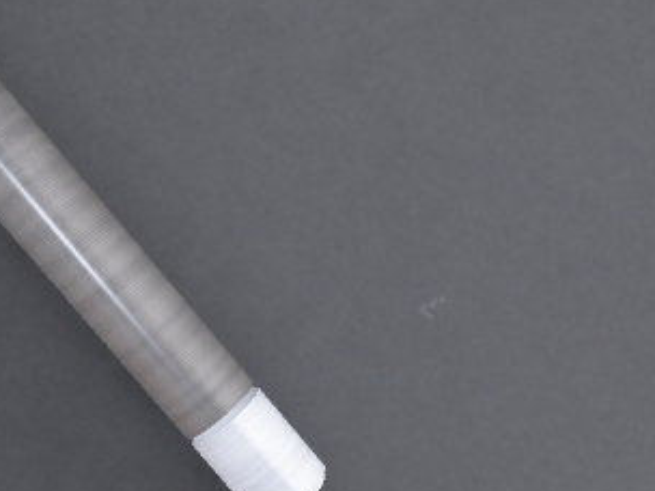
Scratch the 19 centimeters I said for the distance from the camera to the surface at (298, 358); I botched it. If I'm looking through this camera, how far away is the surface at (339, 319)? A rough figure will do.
Somewhere near 14 centimeters.
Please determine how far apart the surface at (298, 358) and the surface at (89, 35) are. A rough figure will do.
Close to 5 centimeters.
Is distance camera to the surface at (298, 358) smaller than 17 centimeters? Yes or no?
yes
